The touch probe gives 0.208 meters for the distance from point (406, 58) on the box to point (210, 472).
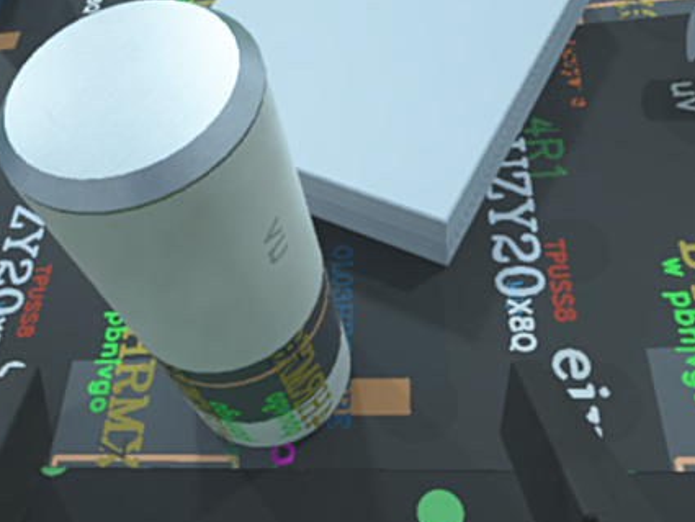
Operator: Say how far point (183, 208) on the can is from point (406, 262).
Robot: Measured point to point, point (183, 208) on the can and point (406, 262) are 0.186 meters apart.
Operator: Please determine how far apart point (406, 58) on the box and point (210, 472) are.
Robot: Point (406, 58) on the box and point (210, 472) are 0.208 meters apart.
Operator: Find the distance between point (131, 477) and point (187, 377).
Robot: Measured in 3D, the distance from point (131, 477) to point (187, 377) is 0.088 meters.
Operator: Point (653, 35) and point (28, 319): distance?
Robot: From point (653, 35) to point (28, 319) it is 0.344 meters.
